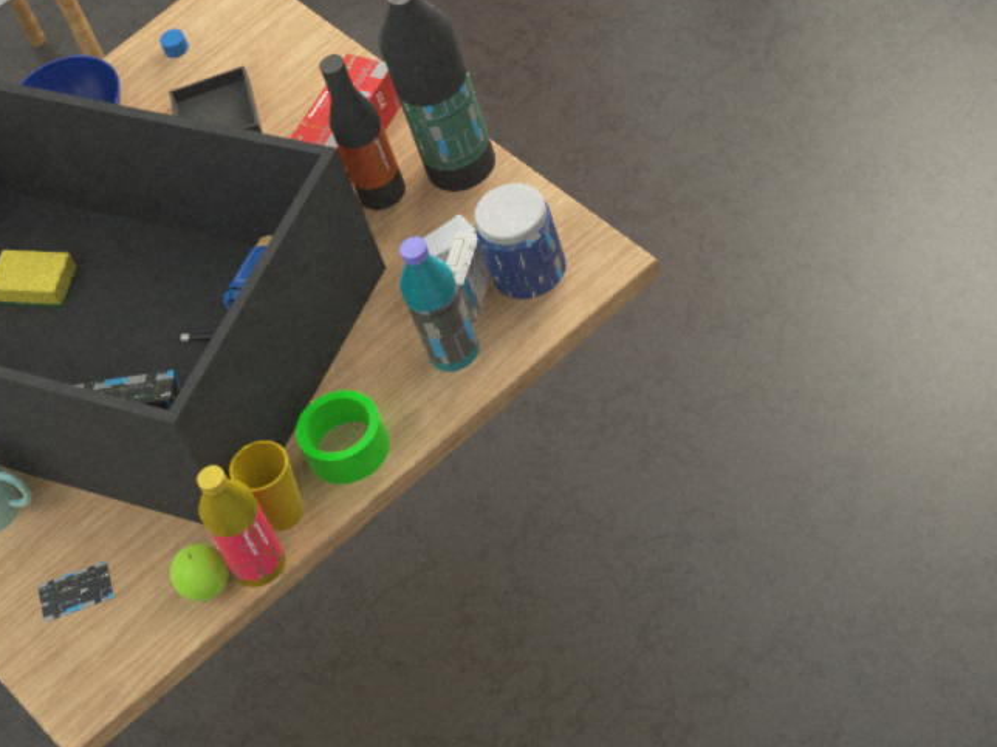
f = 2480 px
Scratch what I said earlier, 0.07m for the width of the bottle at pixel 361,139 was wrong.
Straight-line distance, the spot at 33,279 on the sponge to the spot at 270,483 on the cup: 0.48m.
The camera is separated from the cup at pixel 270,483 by 2.82m.
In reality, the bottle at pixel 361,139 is 0.06m wide.
